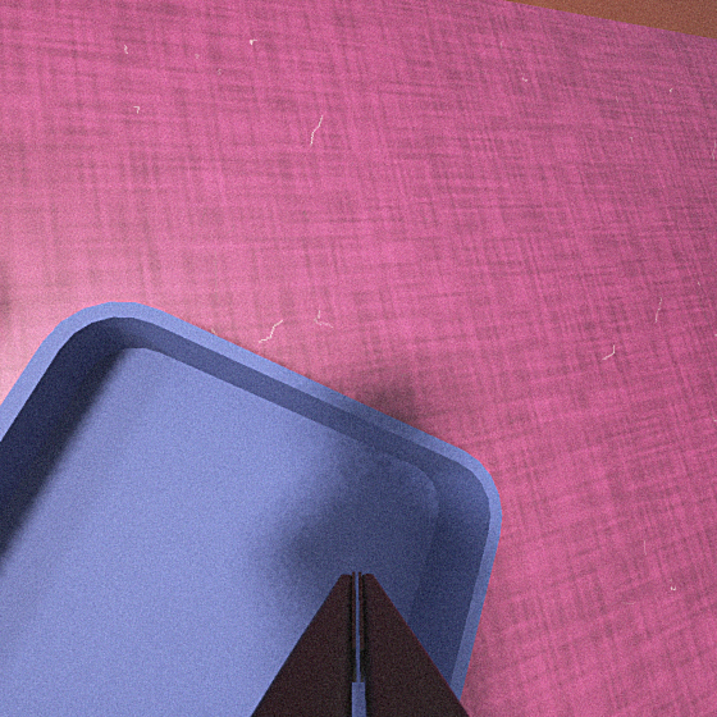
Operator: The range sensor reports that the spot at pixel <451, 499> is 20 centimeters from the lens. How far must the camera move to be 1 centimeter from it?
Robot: 19 centimeters
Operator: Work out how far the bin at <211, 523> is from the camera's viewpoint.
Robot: 18 centimeters
